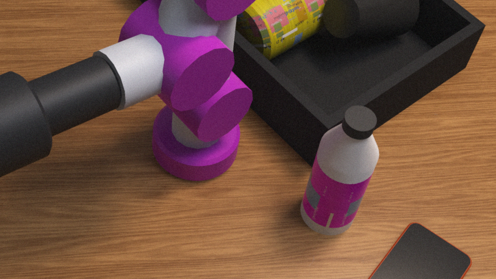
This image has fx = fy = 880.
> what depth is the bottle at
~83.2 cm
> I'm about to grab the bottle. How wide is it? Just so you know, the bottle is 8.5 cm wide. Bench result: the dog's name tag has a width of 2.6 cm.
8.5 cm
